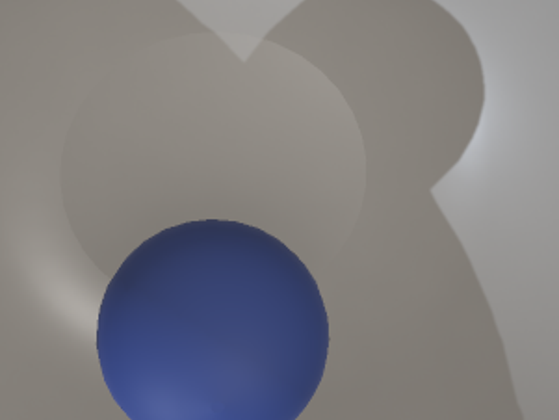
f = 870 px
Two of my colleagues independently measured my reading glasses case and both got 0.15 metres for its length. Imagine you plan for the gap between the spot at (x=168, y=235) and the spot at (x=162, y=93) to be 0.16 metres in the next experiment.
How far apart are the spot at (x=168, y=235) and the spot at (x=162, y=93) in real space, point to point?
0.027 metres
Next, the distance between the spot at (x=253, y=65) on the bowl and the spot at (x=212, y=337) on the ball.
0.05 metres
